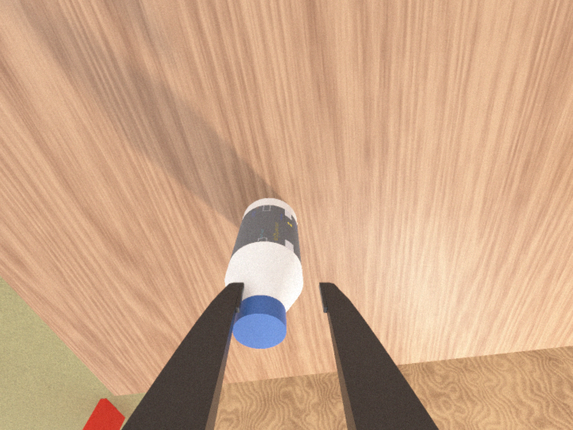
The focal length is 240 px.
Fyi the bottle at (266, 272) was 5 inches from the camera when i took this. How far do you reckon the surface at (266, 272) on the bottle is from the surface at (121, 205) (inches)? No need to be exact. 6 inches
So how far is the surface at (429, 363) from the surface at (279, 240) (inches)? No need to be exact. 21 inches
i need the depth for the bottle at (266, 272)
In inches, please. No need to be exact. 5 inches
